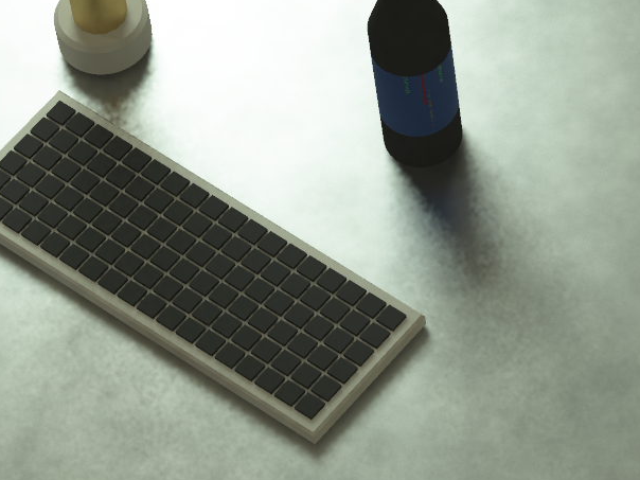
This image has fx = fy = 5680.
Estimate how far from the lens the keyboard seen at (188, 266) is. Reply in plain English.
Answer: Relative to the camera, the keyboard seen at (188, 266) sits at a depth of 4.22 m.
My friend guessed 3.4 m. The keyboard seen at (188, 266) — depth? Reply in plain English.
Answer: The depth of the keyboard seen at (188, 266) is 4.22 m.
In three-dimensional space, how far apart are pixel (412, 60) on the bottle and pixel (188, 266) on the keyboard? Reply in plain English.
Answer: The Euclidean distance from pixel (412, 60) on the bottle to pixel (188, 266) on the keyboard measures 0.23 m.
